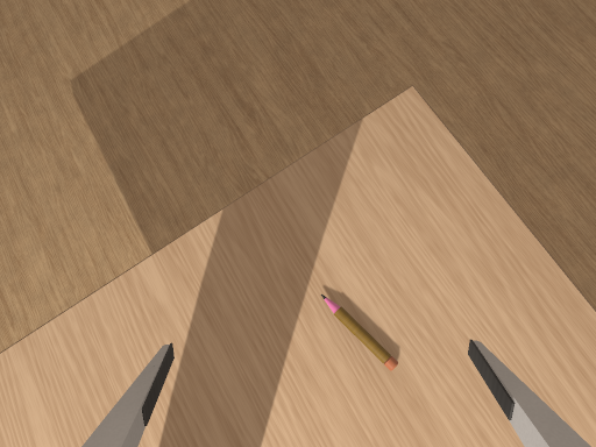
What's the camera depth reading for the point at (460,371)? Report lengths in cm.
35.7 centimeters
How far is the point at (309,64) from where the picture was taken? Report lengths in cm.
140.8 centimeters
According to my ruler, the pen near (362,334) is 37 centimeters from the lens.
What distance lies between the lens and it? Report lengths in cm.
37 centimeters
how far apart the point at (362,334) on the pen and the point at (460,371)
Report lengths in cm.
8.6 centimeters
